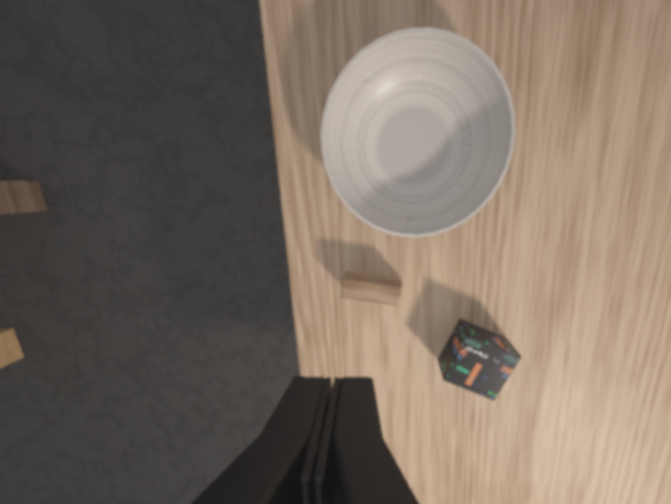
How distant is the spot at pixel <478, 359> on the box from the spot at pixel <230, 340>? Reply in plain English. Straight line: 1.176m.
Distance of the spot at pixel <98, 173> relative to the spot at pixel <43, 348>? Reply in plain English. Somewhere around 0.807m.
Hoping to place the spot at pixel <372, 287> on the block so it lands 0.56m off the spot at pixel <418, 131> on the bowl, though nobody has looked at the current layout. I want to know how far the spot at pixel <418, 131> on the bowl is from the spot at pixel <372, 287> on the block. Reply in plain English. ~0.179m
